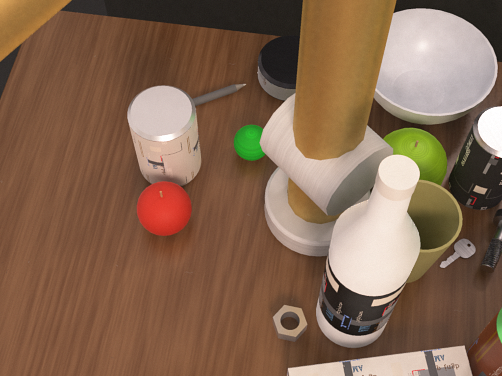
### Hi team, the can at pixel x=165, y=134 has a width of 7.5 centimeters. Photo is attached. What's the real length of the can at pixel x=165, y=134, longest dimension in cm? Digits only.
11.7

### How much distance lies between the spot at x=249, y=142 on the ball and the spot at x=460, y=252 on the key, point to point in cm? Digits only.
28.2

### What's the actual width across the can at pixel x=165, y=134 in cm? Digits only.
7.5

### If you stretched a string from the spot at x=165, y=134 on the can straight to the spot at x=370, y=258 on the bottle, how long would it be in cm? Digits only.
29.5

